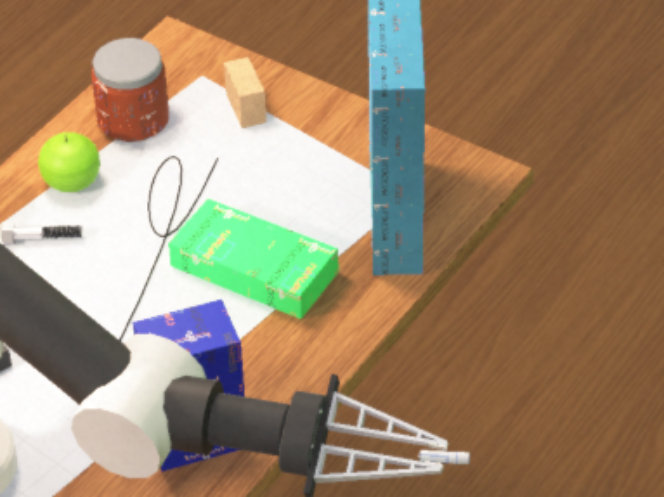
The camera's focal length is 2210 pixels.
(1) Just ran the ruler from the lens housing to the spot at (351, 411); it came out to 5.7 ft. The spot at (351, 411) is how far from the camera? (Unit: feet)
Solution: The spot at (351, 411) sits 5.7 ft from the camera.
